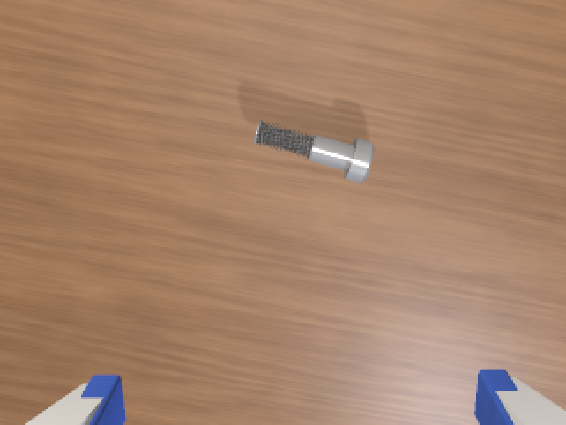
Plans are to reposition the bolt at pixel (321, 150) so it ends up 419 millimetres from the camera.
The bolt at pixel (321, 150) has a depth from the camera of 352 millimetres.
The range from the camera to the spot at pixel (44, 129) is 378 millimetres.
